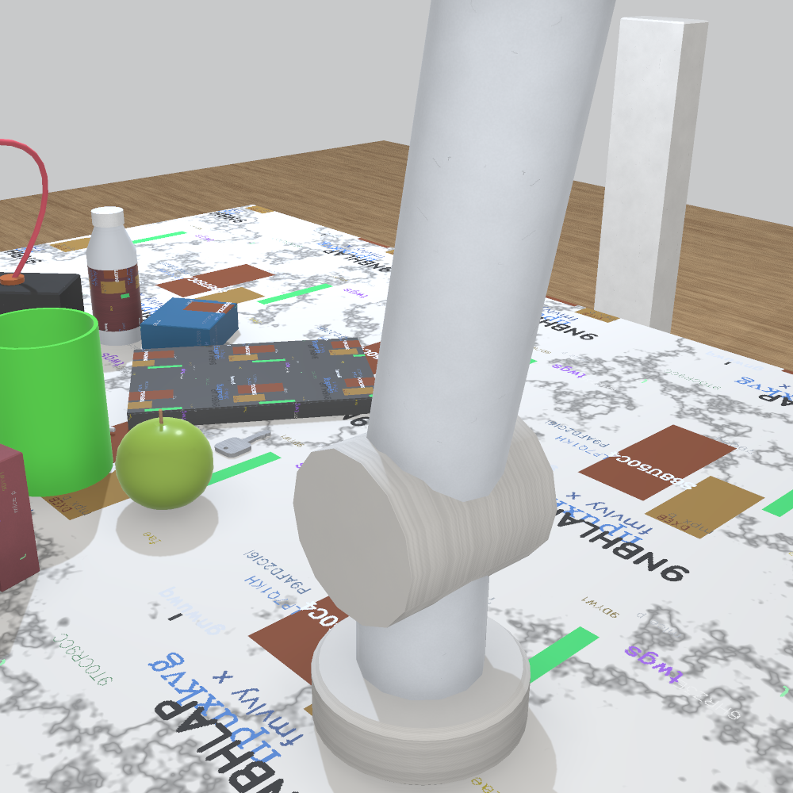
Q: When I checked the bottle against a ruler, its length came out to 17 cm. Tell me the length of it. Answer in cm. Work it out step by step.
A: Real size = 17.0 cm (from the question)
Answer: 17.0 cm
